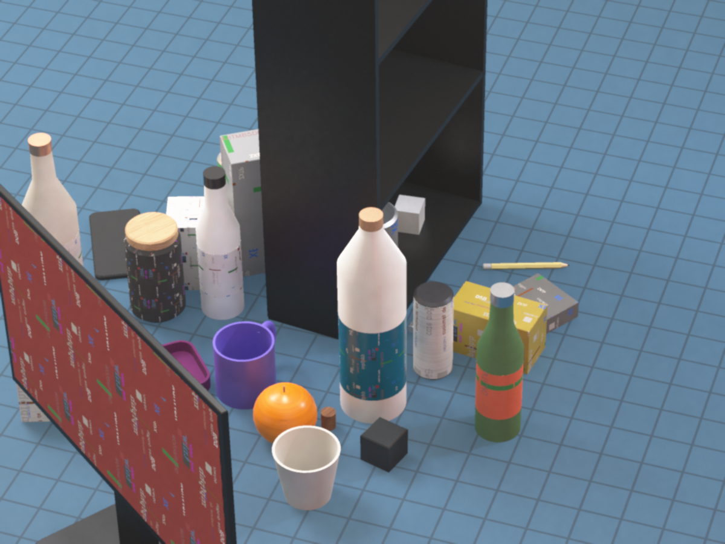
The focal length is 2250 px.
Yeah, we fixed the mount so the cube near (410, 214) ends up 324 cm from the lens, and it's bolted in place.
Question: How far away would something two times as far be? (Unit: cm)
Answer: 648 cm

